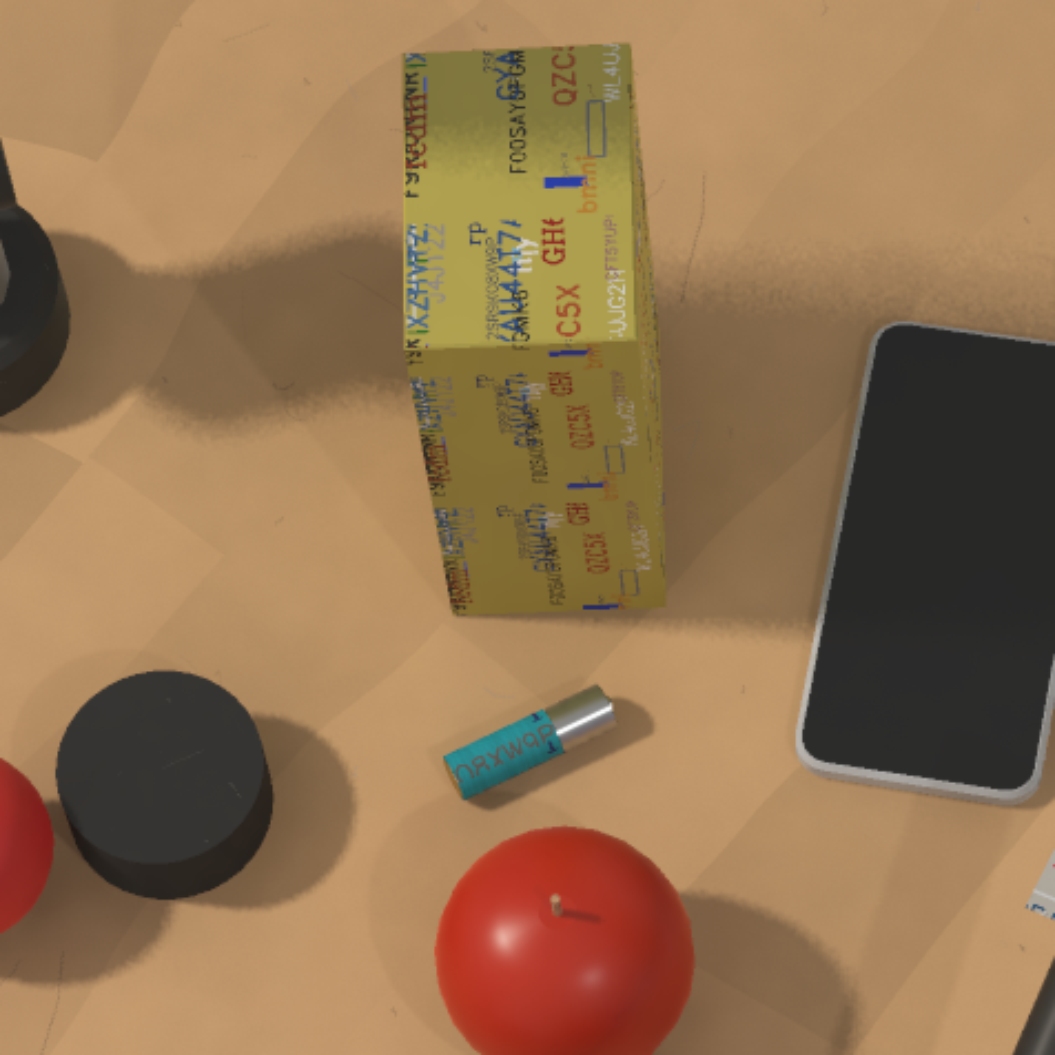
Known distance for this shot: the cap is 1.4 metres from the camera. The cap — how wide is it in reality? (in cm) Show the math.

Distance from the camera = 140.0 cm (as stated)
Endpoints: (66, 817), (262, 752)
Span in the image = √((262 - 66)² + (817 - 752)²) = 206 px
Focal length ≈ 5970 px
Actual span = distance from the camera · span in the image / focal length = 140.0 · 206 / 5970 = 4.8 cm
